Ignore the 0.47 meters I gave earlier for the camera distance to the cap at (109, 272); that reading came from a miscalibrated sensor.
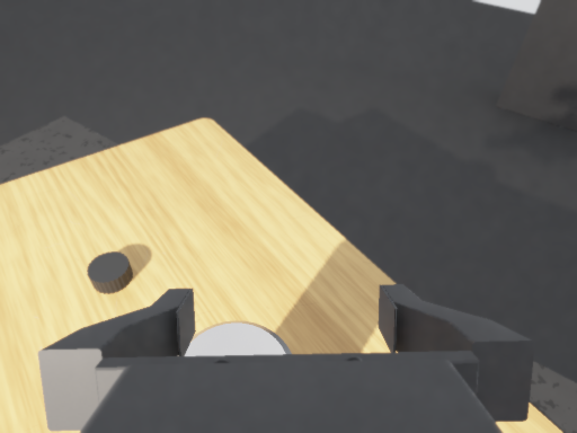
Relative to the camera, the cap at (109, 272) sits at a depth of 0.38 meters.
